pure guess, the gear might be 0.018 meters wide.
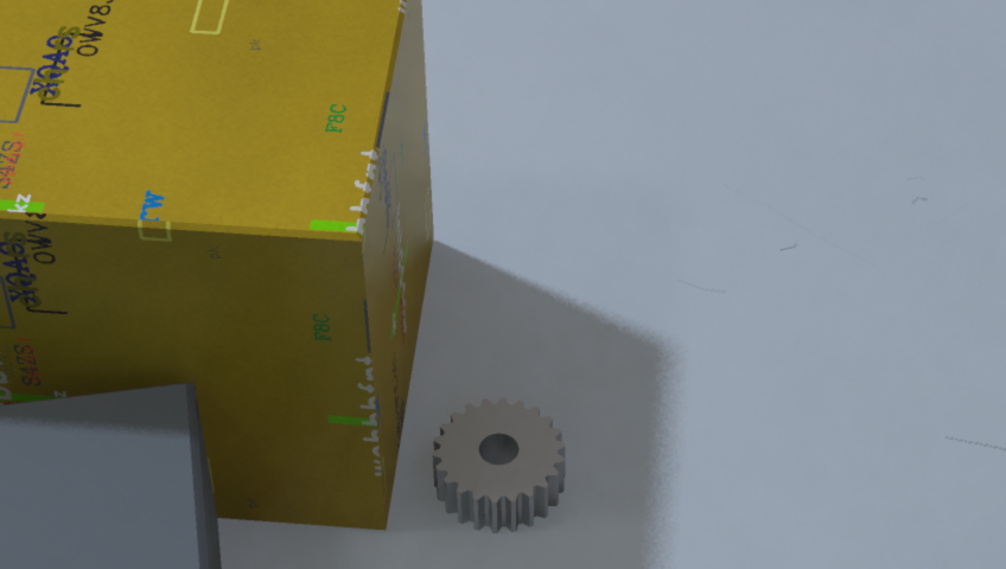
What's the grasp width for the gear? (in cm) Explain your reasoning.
Depth ≈ 41.2 cm
Endpoints: (433, 469), (563, 461)
Size in the image = √((563 - 433)² + (469 - 461)²) = 130 px
Focal length ≈ 2420 px
Physical size = depth · size in the image / focal length = 41.2 · 130 / 2420 = 2.2 cm
